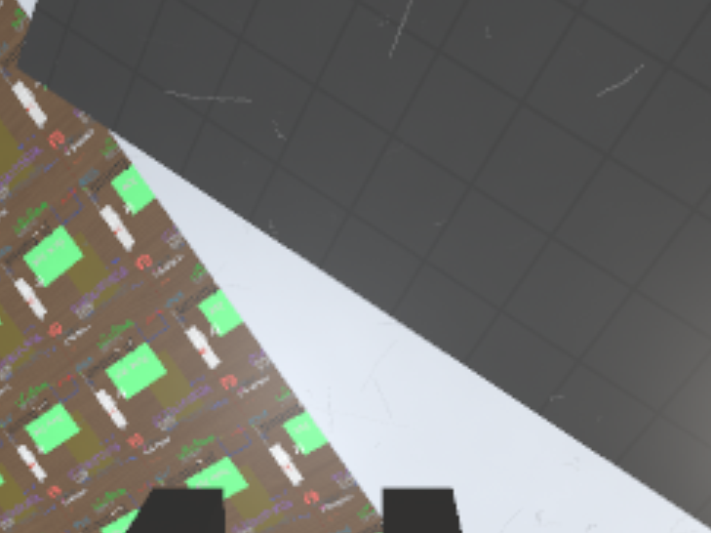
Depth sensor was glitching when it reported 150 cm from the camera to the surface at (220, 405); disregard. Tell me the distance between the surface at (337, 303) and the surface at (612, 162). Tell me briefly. roughly 12.7 cm
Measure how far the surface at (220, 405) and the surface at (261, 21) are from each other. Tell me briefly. Close to 89.4 cm.
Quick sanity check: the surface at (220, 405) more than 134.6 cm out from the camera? no
